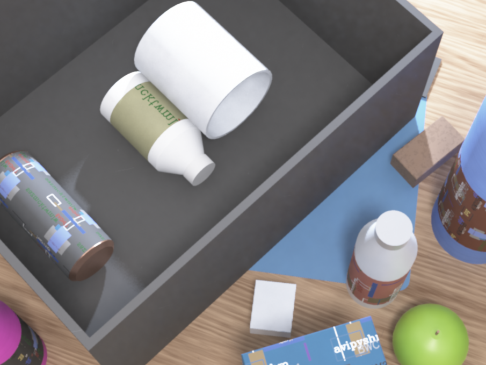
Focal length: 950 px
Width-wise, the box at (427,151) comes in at 38 mm.
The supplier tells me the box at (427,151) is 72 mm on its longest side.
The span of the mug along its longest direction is 133 mm.
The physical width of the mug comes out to 84 mm.
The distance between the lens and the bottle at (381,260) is 788 mm.
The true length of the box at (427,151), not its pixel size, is 72 mm.
